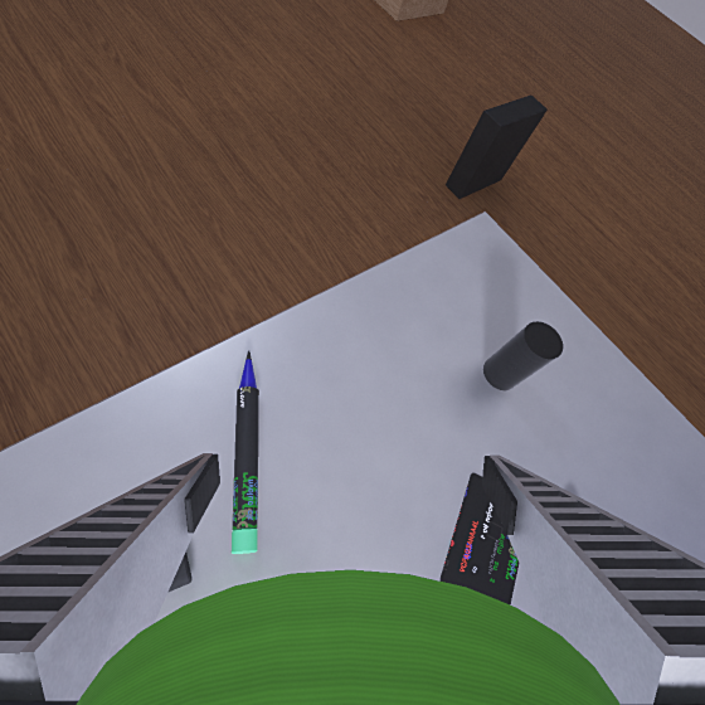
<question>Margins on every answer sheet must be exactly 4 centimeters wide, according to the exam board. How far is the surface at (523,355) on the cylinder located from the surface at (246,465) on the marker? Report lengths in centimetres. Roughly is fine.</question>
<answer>about 23 centimeters</answer>
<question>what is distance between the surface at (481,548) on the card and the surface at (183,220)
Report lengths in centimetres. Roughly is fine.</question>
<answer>about 146 centimeters</answer>
